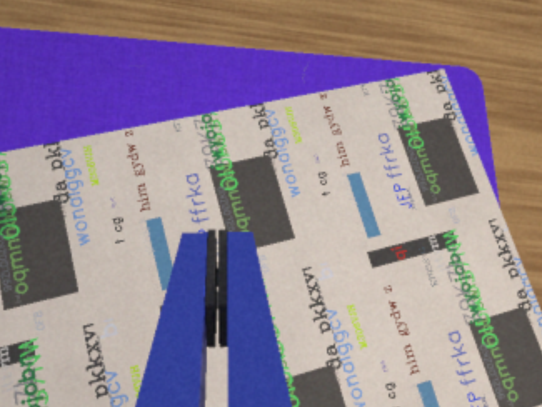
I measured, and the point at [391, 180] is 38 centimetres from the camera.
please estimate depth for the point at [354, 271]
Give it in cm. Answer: 35.8 centimetres
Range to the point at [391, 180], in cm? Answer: 38 centimetres
